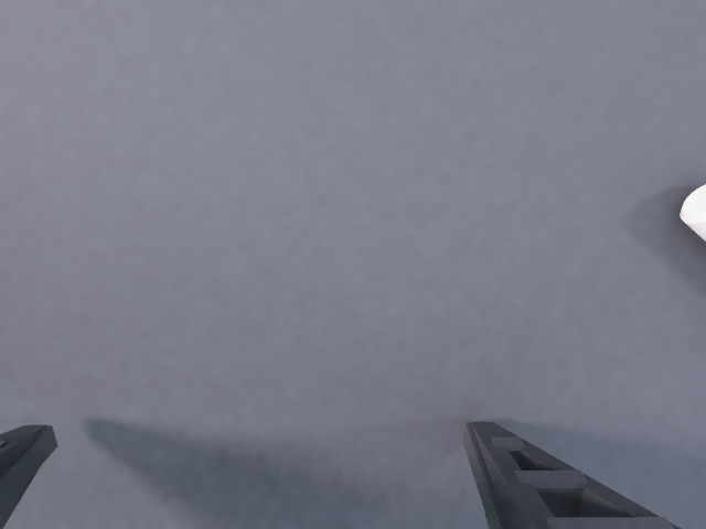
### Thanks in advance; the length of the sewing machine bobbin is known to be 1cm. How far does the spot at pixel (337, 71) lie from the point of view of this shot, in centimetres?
7cm, roughly.

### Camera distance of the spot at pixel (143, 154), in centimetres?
I'd estimate 7.5cm.

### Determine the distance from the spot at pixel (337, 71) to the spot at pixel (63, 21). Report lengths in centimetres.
Looks like 4.3cm.

